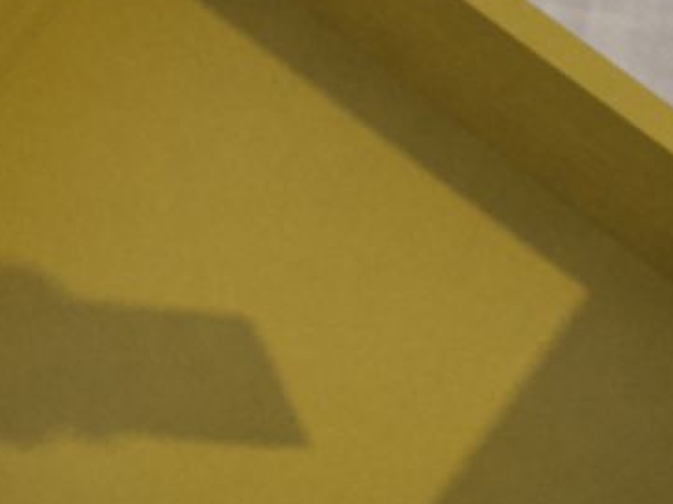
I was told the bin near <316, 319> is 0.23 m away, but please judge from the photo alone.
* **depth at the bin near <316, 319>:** 0.18 m
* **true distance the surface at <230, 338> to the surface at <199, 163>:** 0.04 m
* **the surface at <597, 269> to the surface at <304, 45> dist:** 0.08 m
